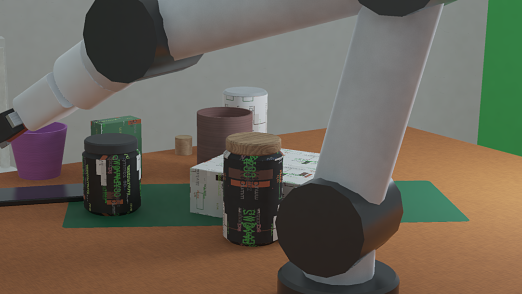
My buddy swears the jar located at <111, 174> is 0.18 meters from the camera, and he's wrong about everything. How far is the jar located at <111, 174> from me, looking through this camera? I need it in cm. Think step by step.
Physical size: about 11.3 cm
Edges: (110, 133), (112, 215)
Size in pixels = sqrt((112 - 110)^2 + (215 - 133)^2) = 82 px
Focal length: about 980 px
Distance = focal length * physical size / size in pixels = 980 * 11.3 / 82 = 135.0 cm
